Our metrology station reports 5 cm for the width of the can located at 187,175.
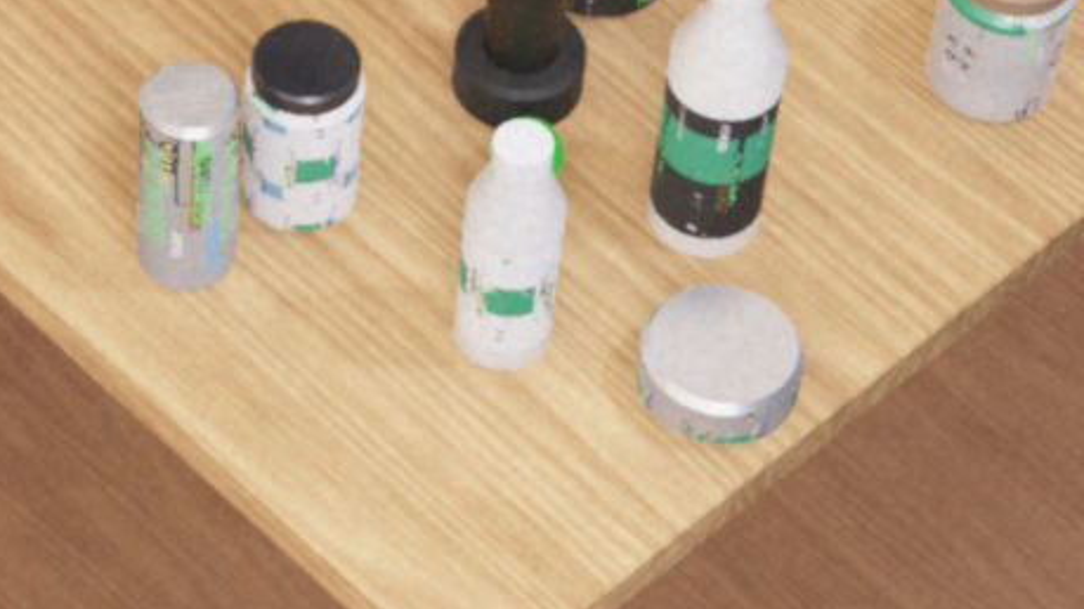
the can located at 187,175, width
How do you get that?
Actual span = 5.0 cm, as given
There's nothing to calculate: the width is 5.0 cm.
